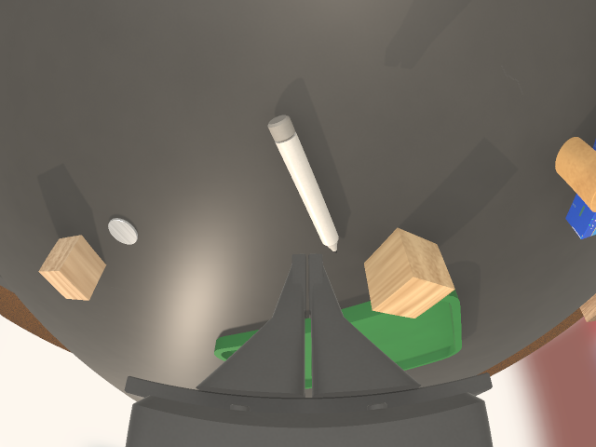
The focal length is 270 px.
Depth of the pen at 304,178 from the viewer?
4.8 inches.
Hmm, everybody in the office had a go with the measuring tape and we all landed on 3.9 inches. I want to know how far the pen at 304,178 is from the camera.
3.9 inches.
